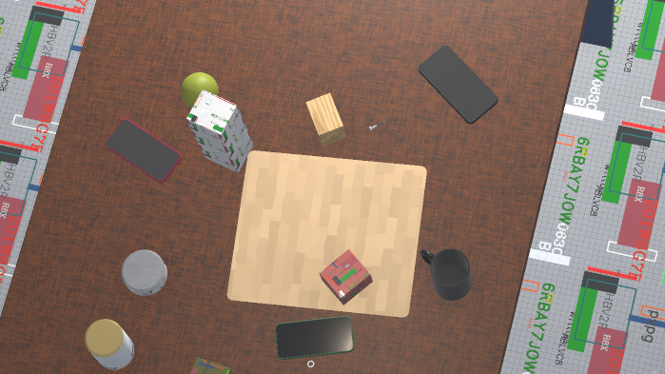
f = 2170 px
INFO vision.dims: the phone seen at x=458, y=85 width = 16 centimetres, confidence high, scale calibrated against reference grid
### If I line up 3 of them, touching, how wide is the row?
48 centimetres

